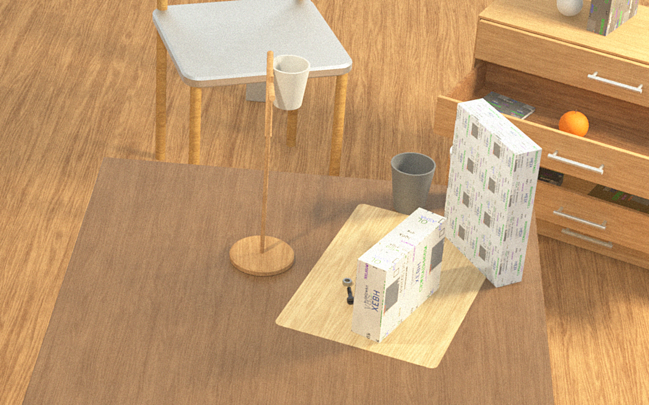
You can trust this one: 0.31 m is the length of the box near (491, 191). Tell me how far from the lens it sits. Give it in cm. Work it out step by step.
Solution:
Actual span = 31.0 cm, as given
Edge pixels: (481, 272), (501, 114)
Span in the image = sqrt((501 - 481)^2 + (272 - 114)^2) = 159 px
Focal length: about 1650 px
Distance from the camera = focal length * actual span / span in the image = 1650 * 31.0 / 159 = 321.7 cm
